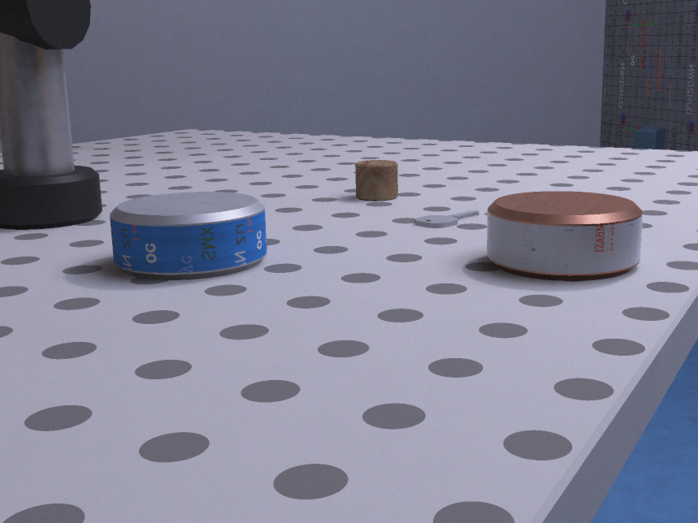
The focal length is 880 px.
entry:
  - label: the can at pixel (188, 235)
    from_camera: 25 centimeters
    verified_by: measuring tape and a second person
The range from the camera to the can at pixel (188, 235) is 25 centimeters.
